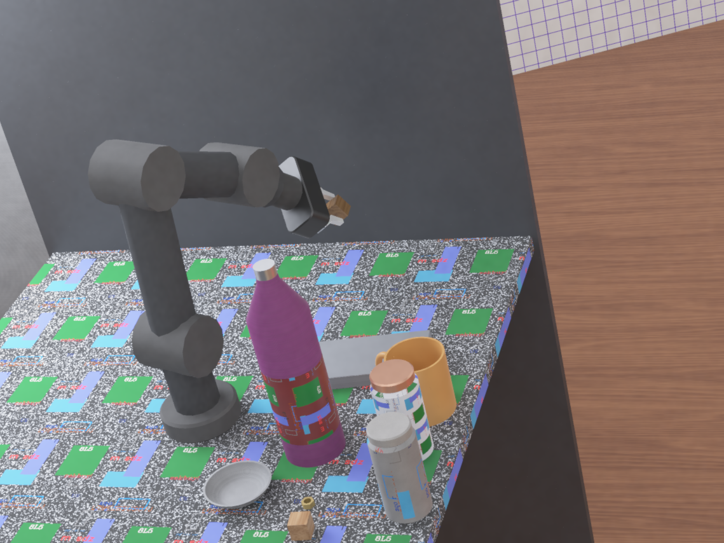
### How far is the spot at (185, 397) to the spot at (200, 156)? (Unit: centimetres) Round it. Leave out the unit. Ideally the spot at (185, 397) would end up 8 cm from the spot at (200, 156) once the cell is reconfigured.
35

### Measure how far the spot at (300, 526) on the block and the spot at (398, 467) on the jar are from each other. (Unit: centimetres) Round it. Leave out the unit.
16

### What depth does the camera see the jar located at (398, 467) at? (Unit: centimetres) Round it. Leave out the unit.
200

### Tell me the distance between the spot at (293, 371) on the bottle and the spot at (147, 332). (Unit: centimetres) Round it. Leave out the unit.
26

